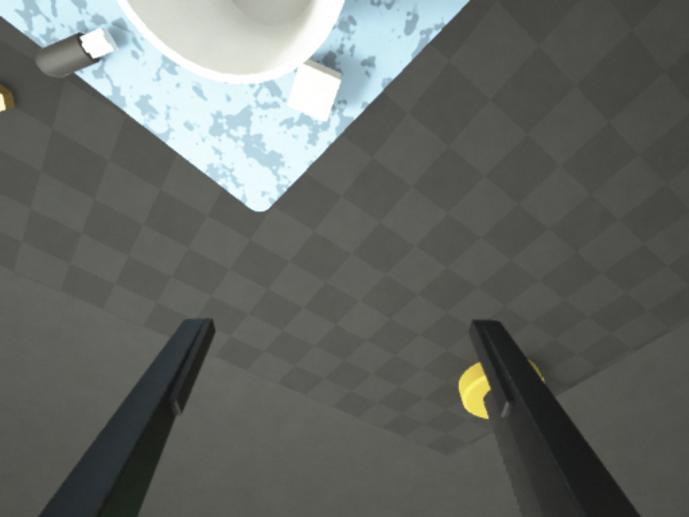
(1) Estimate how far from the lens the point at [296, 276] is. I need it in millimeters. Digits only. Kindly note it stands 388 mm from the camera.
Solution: 388
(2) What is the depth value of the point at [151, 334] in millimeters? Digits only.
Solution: 1671
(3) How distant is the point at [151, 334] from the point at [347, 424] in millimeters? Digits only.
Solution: 1159
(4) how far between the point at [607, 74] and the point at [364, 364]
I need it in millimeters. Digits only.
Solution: 376
